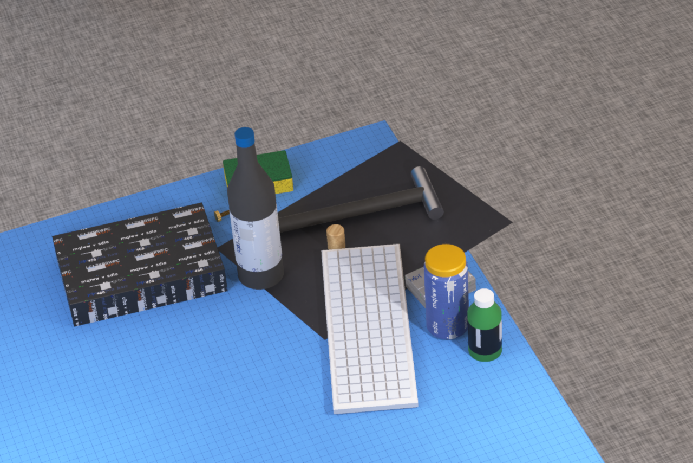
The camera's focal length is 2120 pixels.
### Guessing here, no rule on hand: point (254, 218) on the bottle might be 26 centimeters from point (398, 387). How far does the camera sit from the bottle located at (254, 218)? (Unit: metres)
3.35

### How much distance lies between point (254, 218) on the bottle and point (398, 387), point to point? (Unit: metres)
0.36

